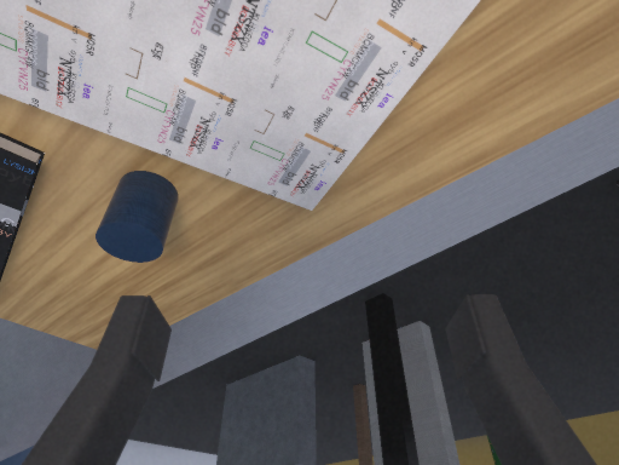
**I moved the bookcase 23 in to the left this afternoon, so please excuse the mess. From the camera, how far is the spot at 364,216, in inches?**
10.1 in

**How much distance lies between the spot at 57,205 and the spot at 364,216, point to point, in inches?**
7.8 in

